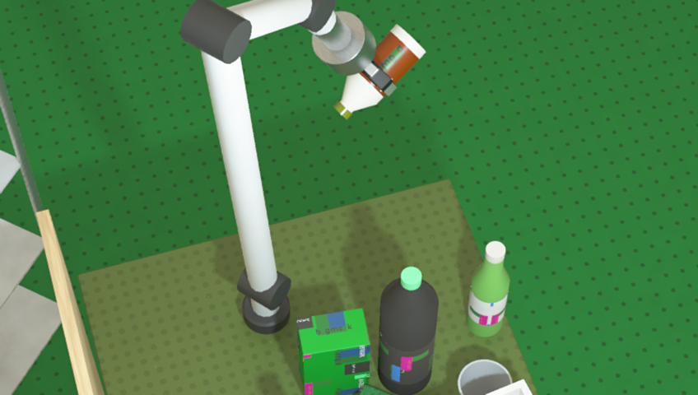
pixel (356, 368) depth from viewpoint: 2.42 meters.
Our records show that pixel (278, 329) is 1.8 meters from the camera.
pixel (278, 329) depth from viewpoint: 1.8 meters.
